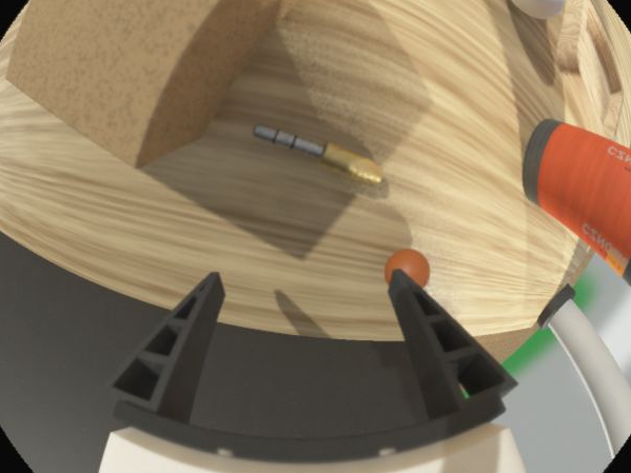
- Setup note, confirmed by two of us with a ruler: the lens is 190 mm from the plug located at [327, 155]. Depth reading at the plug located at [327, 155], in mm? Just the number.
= 190
